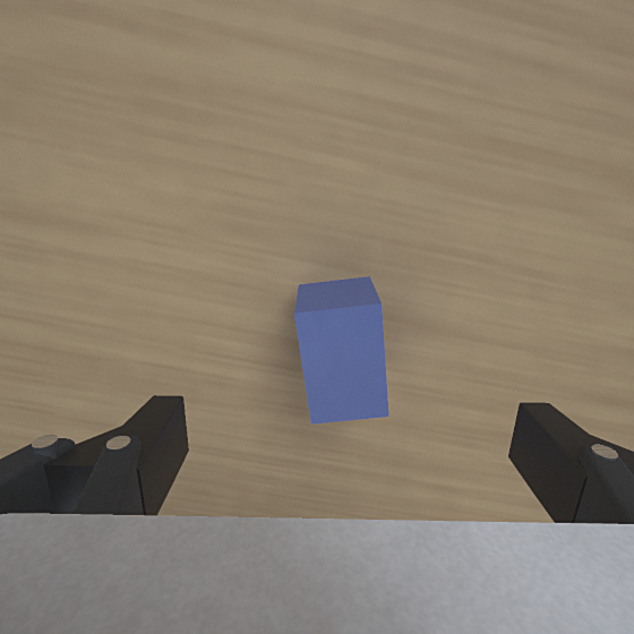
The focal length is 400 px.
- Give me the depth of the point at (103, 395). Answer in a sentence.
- The camera is separated from the point at (103, 395) by 0.205 m.
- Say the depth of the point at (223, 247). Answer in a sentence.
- In camera coordinates, the point at (223, 247) has a depth of 0.176 m.
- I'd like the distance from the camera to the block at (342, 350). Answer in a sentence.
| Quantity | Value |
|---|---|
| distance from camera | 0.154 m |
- The block at (342, 350) has a depth from the camera of 0.154 m.
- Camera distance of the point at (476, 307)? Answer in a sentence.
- Along the camera's viewing axis, the point at (476, 307) is 0.186 m out.
